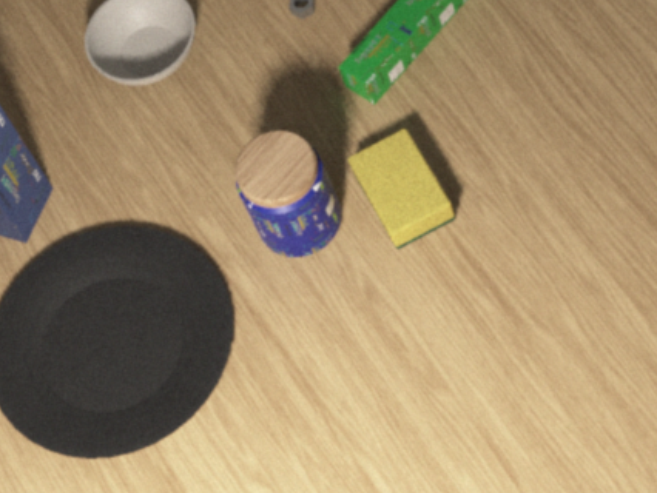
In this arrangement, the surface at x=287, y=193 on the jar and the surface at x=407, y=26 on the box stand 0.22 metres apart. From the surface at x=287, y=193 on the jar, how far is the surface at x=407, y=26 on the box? 0.22 metres.
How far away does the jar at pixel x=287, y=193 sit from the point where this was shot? About 1.86 metres.
